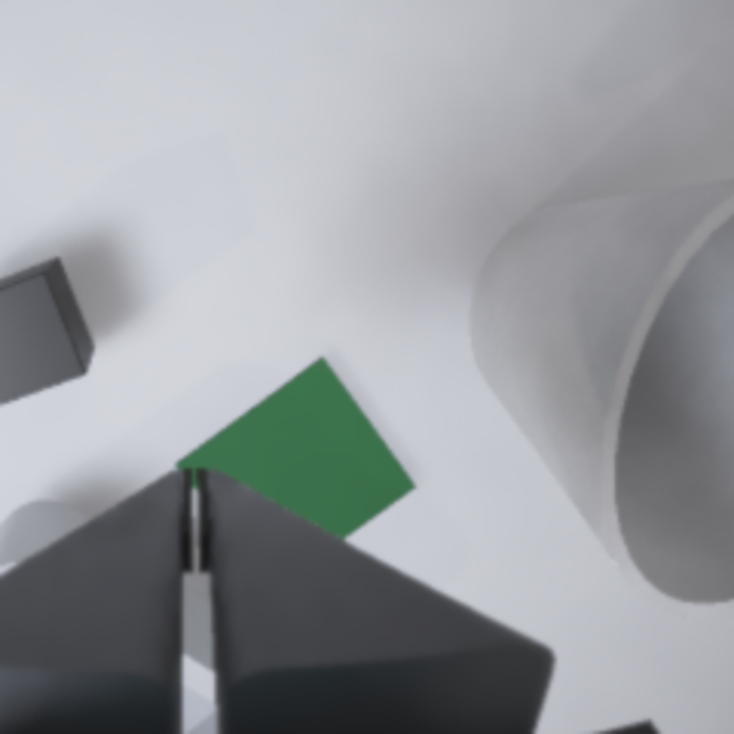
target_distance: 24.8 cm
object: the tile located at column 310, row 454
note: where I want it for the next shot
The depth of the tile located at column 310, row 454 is 20.4 cm.
